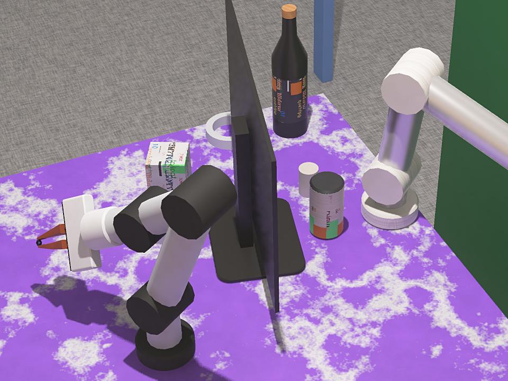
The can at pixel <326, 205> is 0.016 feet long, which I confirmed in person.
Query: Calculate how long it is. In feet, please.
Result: 0.016 feet can't be right. It looks like about 0.4 feet.
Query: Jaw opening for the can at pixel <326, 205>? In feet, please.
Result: 0.2 feet
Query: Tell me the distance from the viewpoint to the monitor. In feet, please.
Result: 6.8 feet
